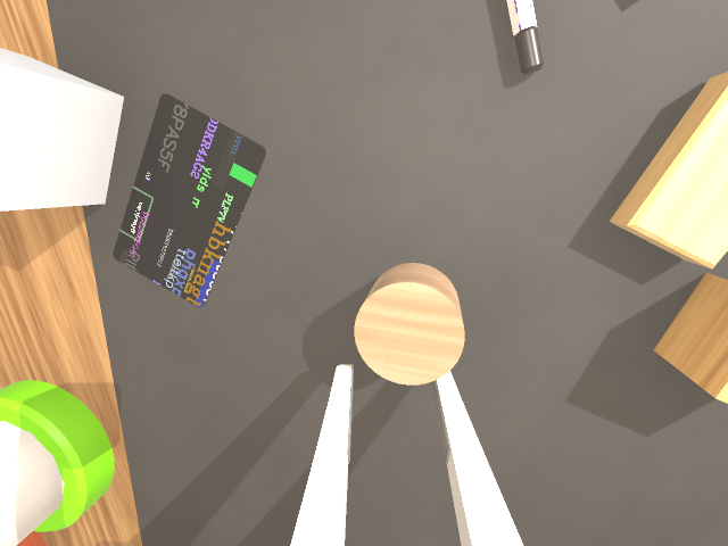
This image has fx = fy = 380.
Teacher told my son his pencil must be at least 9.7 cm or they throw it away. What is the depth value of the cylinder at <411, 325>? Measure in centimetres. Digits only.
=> 13.7
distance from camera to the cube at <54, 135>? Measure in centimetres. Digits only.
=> 14.8
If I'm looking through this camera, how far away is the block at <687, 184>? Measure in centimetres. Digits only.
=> 12.5
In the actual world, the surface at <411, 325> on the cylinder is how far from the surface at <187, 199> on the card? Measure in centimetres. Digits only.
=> 12
